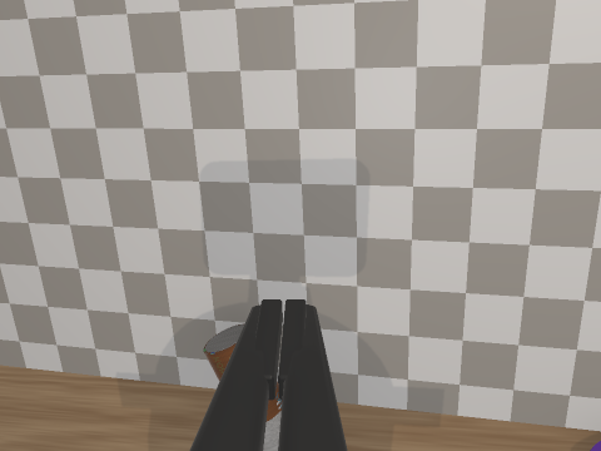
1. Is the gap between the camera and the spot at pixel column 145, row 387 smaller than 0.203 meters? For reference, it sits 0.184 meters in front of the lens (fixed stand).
yes
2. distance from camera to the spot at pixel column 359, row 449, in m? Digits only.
0.172
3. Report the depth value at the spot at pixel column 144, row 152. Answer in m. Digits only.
0.152
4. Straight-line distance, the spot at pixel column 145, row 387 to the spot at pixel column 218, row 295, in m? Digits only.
0.049
